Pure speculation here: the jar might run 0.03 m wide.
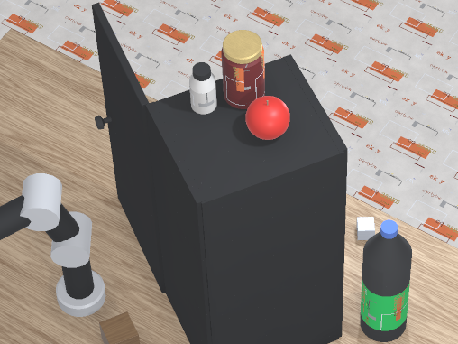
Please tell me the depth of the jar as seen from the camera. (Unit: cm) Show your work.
Actual size ≈ 6.8 cm
Edge pixels: (222, 70), (263, 68)
Apparent size = √((263 − 222)² + (70 − 68)²) = 41 px
Focal length ≈ 1780 px
Depth = focal length × actual size / apparent size = 1780 × 6.8 / 41 = 295.2 cm
